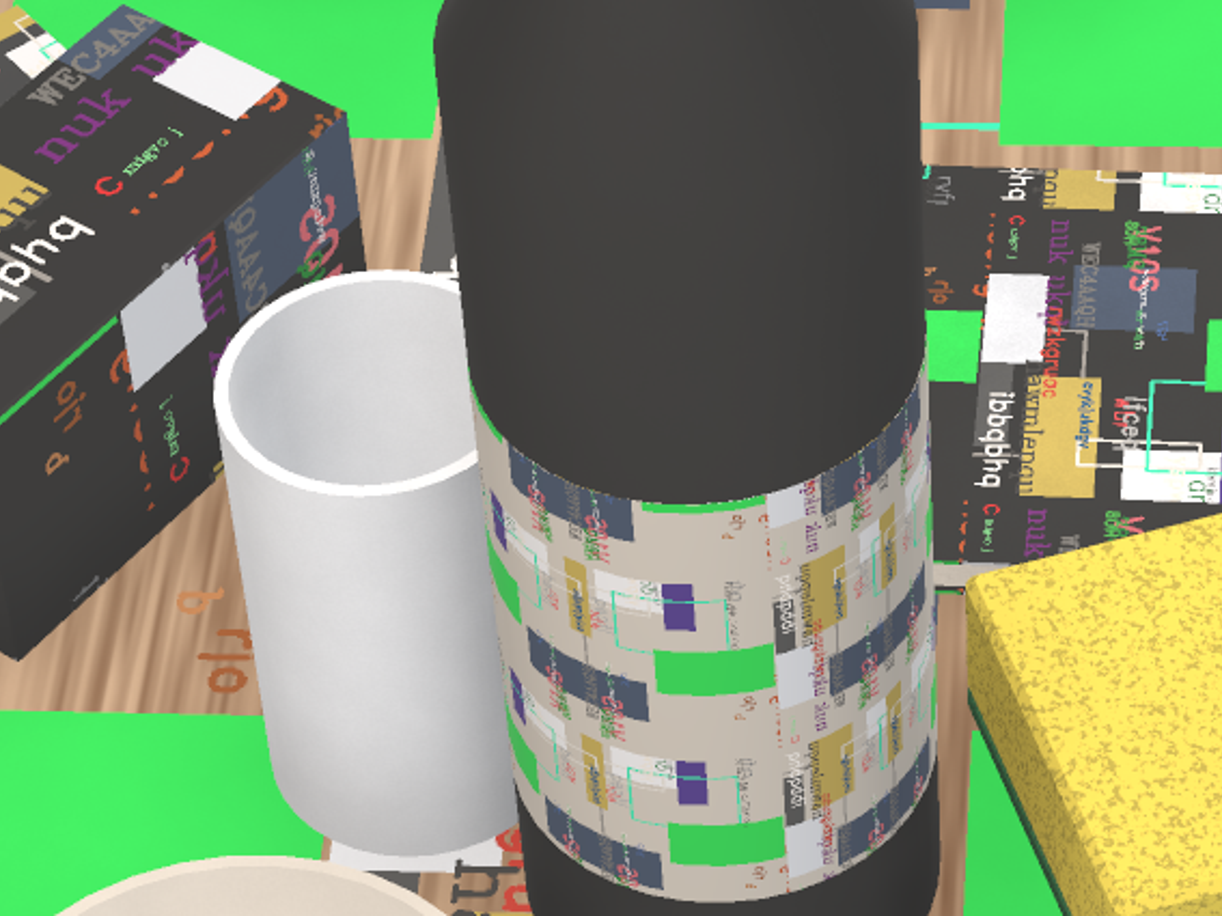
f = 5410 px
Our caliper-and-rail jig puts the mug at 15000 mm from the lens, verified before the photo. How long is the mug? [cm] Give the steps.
15000 mm can't be right, so I'll go by the picture.
Distance ≈ 113.1 cm
Edges: (329, 279), (393, 853)
Apparent size = sqrt((393 - 329)^2 + (853 - 279)^2) = 578 px
Physical size = distance * apparent size / focal length = 113.1 * 578 / 5410 = 12.1 cm
